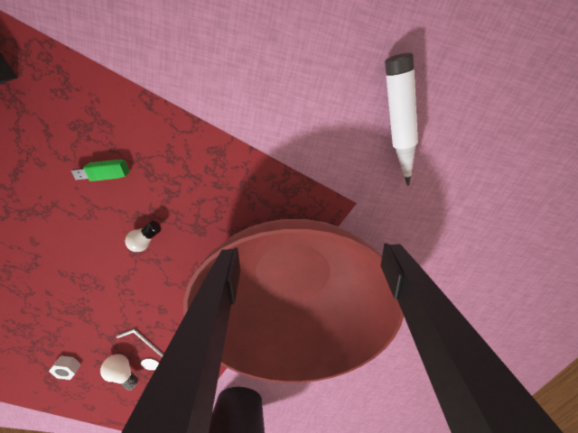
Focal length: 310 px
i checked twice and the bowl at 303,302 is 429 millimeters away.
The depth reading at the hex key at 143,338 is 470 millimeters.
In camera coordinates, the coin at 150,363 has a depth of 505 millimeters.
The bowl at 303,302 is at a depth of 429 millimeters.
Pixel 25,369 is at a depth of 515 millimeters.
